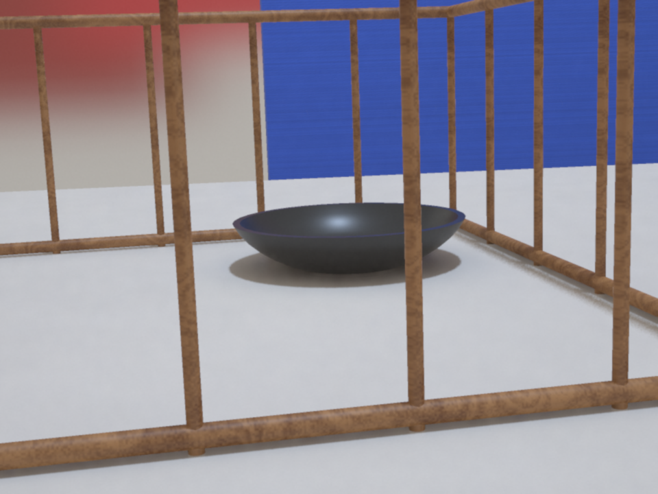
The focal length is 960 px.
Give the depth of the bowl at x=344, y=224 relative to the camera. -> Measured from the camera, the bowl at x=344, y=224 is 43.7 cm away.
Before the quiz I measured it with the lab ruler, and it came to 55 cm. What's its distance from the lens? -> Measured from the camera, the bowl at x=344, y=224 is 55 cm away.
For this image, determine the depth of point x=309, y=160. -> Point x=309, y=160 has a depth from the camera of 164.9 cm.
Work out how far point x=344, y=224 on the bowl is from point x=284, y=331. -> The straight-line distance between point x=344, y=224 on the bowl and point x=284, y=331 is 18.3 cm.
